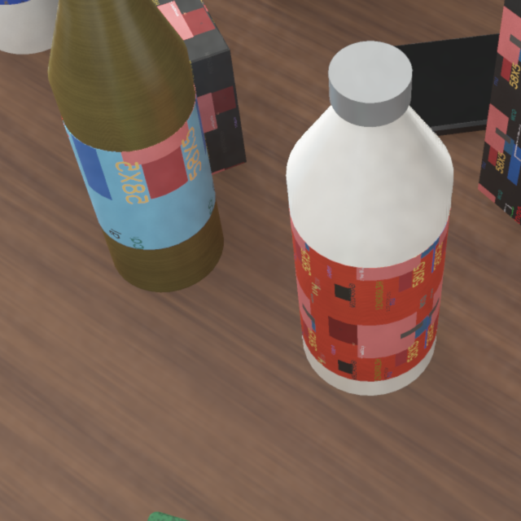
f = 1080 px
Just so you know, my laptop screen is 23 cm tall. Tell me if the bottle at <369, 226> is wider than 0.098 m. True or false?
false
